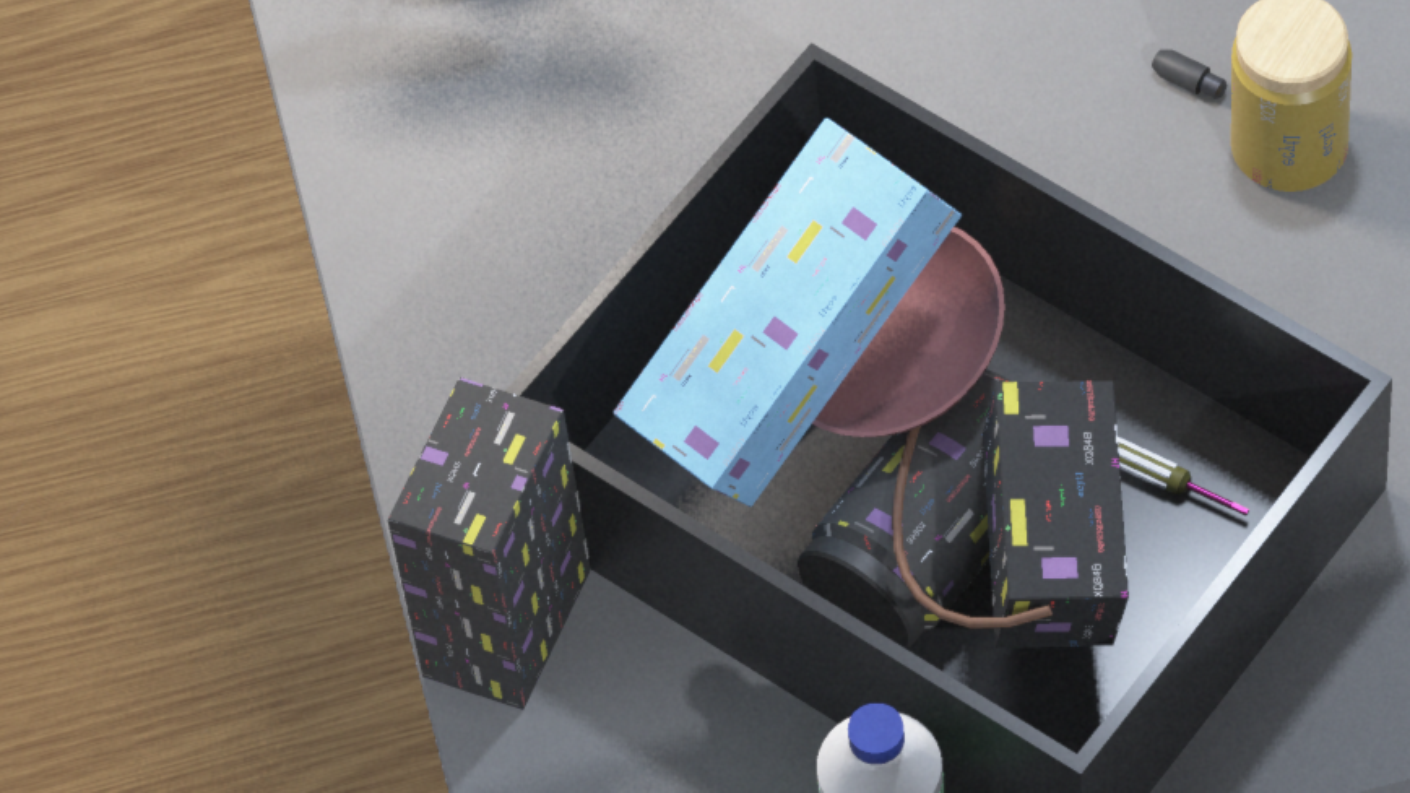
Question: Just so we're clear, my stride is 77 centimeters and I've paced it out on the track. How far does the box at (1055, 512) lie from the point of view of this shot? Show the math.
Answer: Real size ≈ 7.3 cm
Edges: (987, 518), (1122, 509)
Apparent size = sqrt((1122 - 987)^2 + (518 - 509)^2) = 135 px
Focal length ≈ 5880 px
Distance = focal length * real size / apparent size = 5880 * 7.3 / 135 = 318.0 cm
